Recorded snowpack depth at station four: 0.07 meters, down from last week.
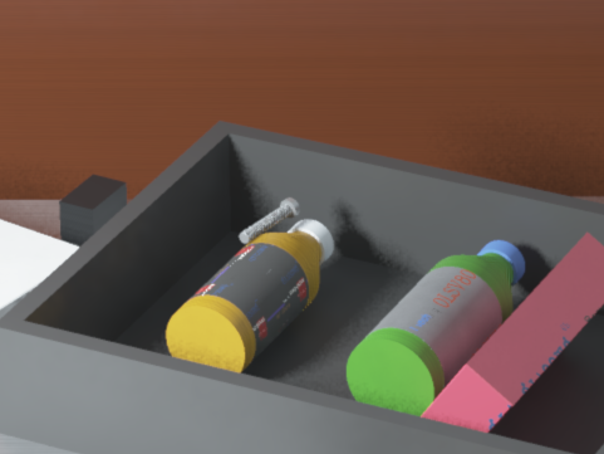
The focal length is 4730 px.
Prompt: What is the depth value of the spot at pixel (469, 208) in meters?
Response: Roughly 3.01 meters.

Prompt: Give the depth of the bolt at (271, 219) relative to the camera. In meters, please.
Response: Roughly 3 meters.

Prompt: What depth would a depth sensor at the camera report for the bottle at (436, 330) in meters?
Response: Roughly 2.87 meters.

